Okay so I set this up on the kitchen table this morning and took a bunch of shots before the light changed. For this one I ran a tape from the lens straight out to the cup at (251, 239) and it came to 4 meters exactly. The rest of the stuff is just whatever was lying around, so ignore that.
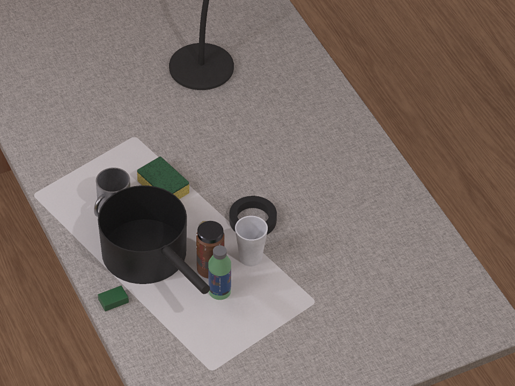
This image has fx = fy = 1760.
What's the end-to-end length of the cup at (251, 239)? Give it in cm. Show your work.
Depth = 400.0 cm, as given
Edges: (251, 216), (251, 266)
Span in pixels = 266 − 216 = 50 px
Real span = depth × span in pixels ÷ focal length = 400.0 × 50 ÷ 1760 = 11.4 cm
